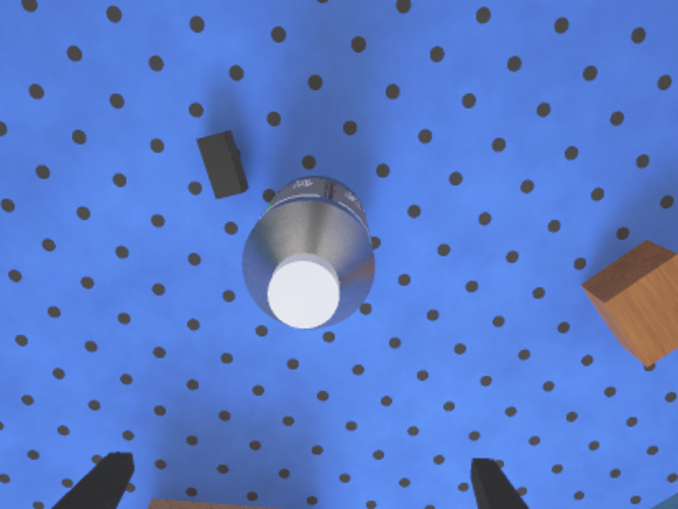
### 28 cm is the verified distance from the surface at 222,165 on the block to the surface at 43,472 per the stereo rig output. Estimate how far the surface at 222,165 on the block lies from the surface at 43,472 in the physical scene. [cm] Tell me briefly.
Straight line: 28 cm.

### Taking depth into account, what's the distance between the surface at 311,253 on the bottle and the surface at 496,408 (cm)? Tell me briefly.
23.4 cm

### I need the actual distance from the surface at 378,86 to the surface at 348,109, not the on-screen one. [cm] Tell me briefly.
It comes to 2.2 cm.

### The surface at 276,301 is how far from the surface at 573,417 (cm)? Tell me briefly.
28.5 cm

